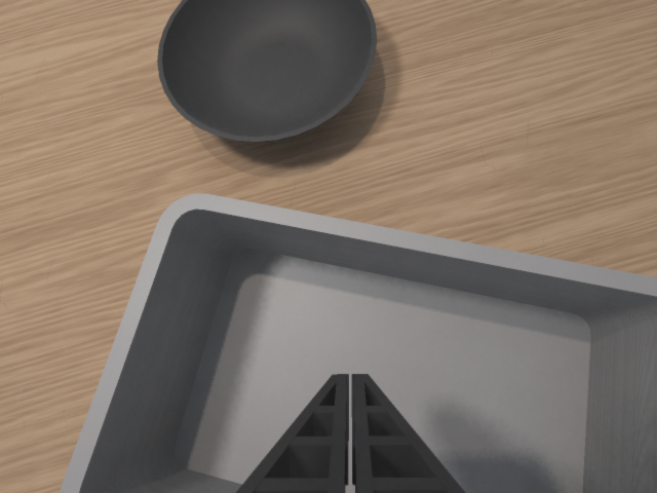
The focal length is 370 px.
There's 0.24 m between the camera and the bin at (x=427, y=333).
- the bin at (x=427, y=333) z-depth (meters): 0.24
